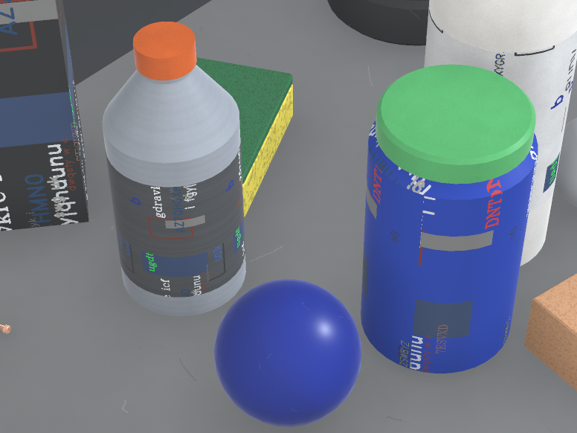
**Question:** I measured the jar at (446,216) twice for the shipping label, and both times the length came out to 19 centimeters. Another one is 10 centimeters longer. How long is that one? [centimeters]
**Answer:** 29 centimeters

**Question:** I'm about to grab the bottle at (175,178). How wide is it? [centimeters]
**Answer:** Around 8 centimeters

